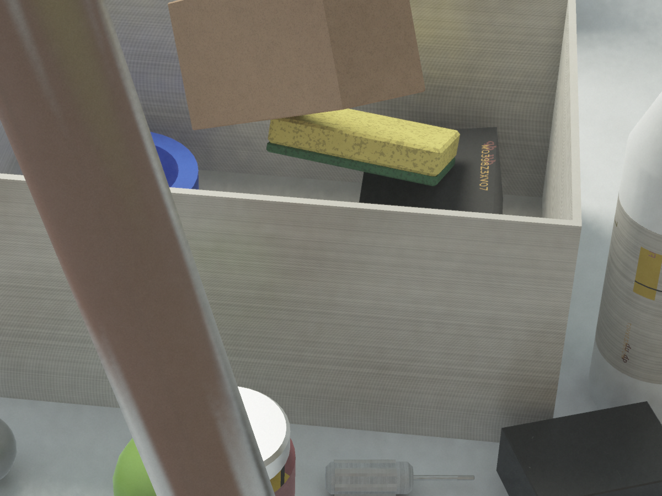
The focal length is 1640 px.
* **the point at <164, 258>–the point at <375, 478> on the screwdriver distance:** 39.8 cm
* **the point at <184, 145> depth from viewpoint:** 120.7 cm
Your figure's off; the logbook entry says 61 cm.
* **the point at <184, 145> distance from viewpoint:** 61 cm
